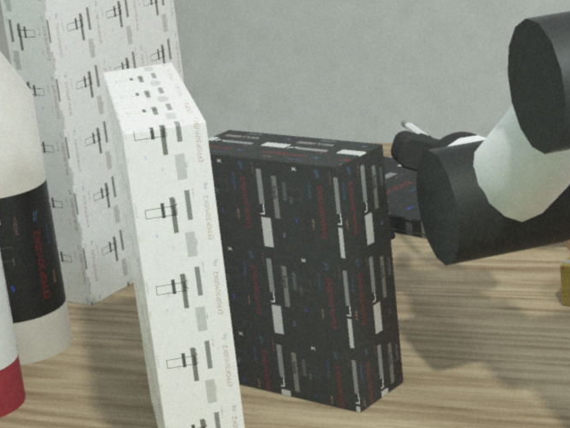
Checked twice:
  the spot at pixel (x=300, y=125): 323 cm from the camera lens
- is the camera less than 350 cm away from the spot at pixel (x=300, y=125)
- Yep
